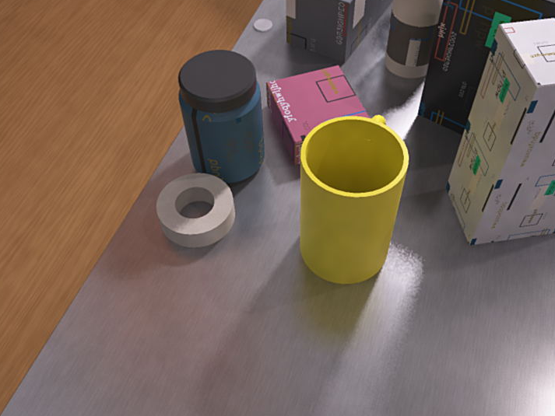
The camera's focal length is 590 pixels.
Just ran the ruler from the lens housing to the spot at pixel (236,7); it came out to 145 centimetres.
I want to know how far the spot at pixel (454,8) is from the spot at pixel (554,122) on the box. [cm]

10.8 cm.

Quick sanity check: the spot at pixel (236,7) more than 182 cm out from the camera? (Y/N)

N.

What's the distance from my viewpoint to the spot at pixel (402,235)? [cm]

35.9 cm.

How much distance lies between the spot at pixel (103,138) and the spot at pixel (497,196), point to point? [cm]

101 cm.

